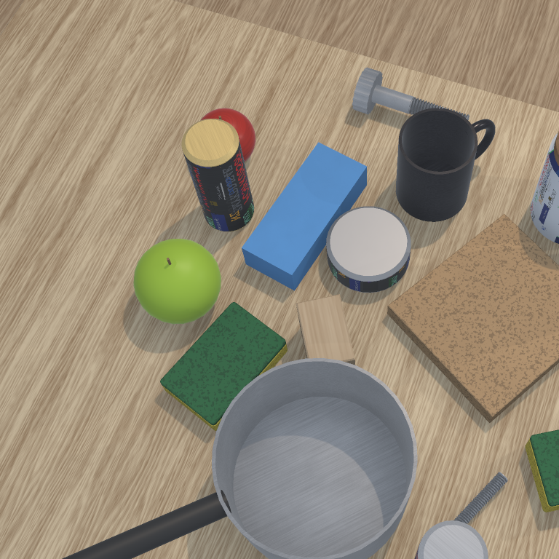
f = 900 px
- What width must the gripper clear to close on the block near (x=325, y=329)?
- 4.1 cm
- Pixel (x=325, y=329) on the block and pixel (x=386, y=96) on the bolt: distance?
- 29.3 cm
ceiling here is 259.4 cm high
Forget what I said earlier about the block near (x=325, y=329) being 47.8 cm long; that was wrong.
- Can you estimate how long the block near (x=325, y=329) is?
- 5.9 cm
